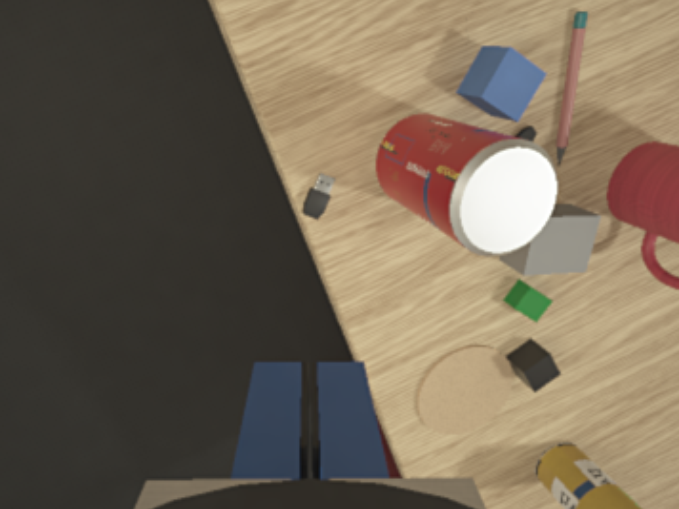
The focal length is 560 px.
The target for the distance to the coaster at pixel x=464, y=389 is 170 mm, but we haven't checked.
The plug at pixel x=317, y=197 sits 399 mm from the camera.
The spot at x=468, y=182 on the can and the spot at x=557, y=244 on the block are 178 mm apart.
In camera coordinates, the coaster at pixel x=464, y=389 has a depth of 509 mm.
